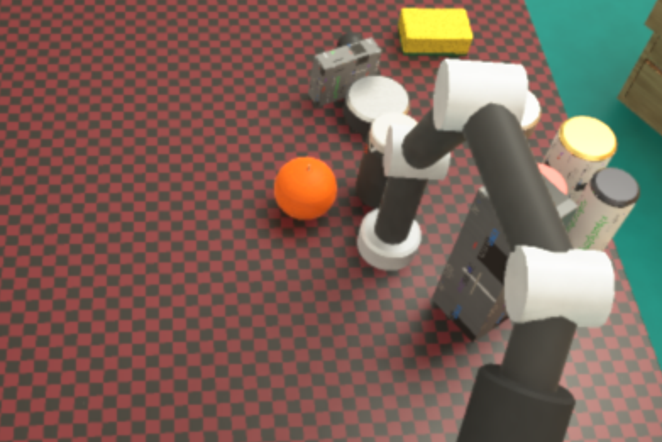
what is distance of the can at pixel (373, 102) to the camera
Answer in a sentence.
Along the camera's viewing axis, the can at pixel (373, 102) is 114.3 centimeters out.
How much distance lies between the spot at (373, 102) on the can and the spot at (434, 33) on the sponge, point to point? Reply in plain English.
Straight-line distance, the spot at (373, 102) on the can to the spot at (434, 33) on the sponge: 16.5 centimeters.
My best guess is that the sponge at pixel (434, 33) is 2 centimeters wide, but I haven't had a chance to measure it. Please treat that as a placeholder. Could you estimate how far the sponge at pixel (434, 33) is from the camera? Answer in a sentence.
The distance between the lens and the sponge at pixel (434, 33) is 122.6 centimeters.
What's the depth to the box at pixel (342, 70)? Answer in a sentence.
Measured from the camera, the box at pixel (342, 70) is 114.2 centimeters away.
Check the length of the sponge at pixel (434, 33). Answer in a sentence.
The span of the sponge at pixel (434, 33) along its longest direction is 9.9 centimeters.
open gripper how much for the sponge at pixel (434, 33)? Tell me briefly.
The width of the sponge at pixel (434, 33) is 6.7 centimeters.
